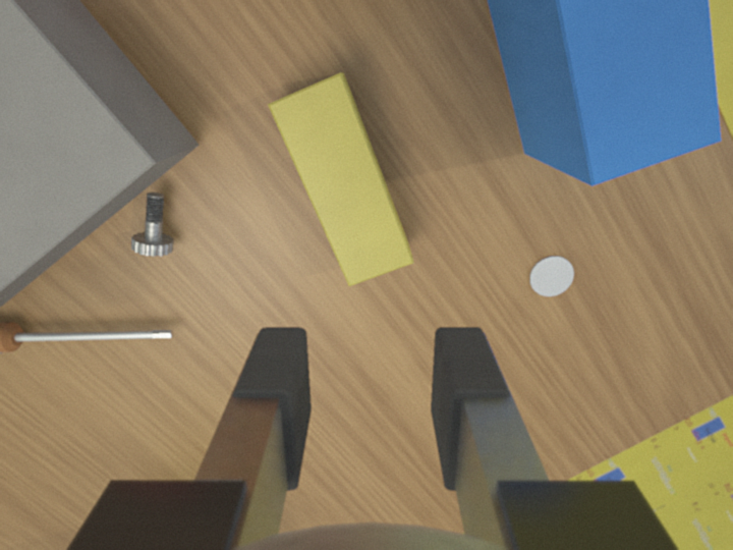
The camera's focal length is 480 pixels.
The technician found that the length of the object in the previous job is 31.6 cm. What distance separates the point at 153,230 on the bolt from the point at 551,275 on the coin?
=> About 20.2 cm apart.
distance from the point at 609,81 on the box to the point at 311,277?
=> approx 16.1 cm
